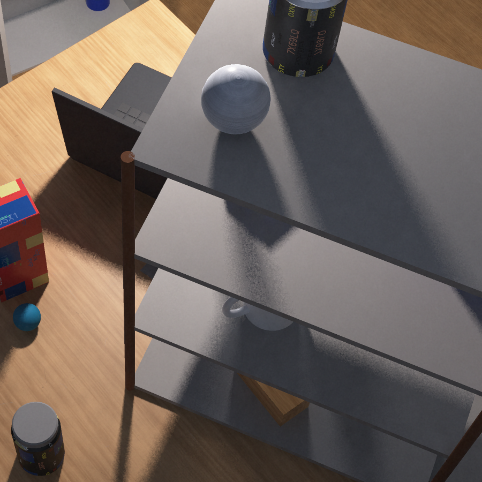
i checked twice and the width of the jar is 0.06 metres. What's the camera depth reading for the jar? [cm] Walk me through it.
Actual span = 6.0 cm (given)
Opposite edges: (14, 444), (61, 432)
Span in pixels = sqrt((61 - 14)**2 + (444 - 432)**2) = 49 px
Focal length ~ 1140 px
Distance from the camera = focal length * actual span / span in pixels = 1140 * 6.0 / 49 = 139.6 cm
